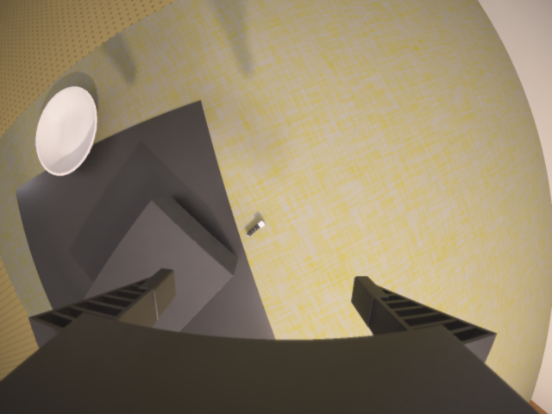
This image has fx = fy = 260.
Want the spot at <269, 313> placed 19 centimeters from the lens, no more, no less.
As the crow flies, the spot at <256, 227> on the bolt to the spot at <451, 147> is 29 centimeters.
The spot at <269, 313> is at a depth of 30.7 centimeters.
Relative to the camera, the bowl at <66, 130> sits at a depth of 26.3 centimeters.
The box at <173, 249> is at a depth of 23.3 centimeters.
